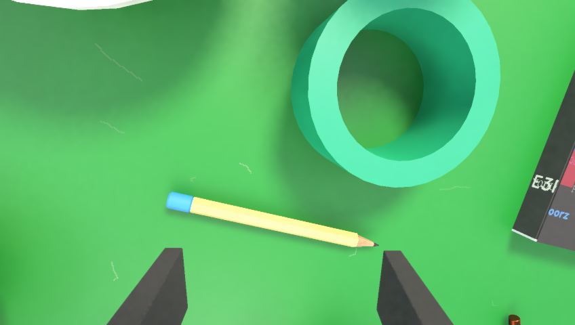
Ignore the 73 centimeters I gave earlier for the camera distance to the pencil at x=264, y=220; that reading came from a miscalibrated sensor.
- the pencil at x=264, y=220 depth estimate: 20 centimeters
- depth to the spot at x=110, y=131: 19 centimeters
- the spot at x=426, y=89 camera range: 21 centimeters
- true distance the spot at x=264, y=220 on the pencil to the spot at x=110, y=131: 11 centimeters
